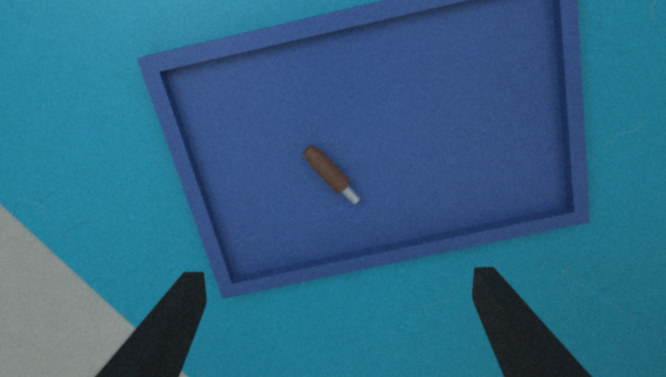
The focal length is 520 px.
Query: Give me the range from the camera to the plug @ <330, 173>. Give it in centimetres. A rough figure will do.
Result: around 26 cm
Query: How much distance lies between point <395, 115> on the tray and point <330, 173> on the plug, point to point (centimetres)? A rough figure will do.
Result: around 4 cm
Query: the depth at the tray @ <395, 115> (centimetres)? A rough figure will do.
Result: around 26 cm
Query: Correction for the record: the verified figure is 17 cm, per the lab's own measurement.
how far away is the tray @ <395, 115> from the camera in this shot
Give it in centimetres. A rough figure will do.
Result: 17 cm
